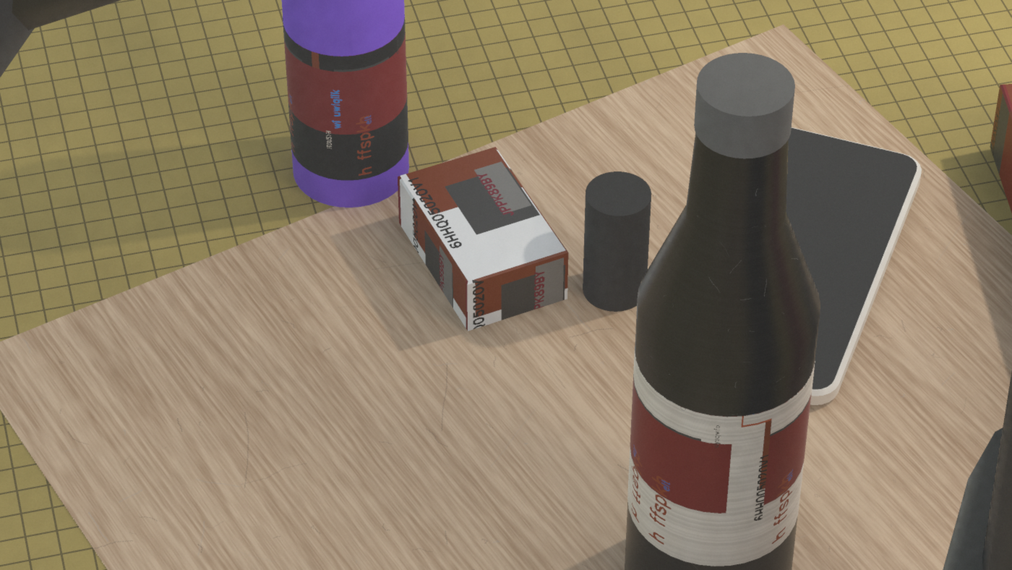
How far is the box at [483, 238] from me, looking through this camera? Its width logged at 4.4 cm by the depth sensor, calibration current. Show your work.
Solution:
True size: about 4.4 cm (from the question)
Edge pixels: (430, 270), (535, 204)
Apparent size = sqrt((535 - 430)^2 + (270 - 204)^2) = 124 px
Focal length: about 2860 px
Depth = focal length * true size / apparent size = 2860 * 4.4 / 124 = 101.5 cm
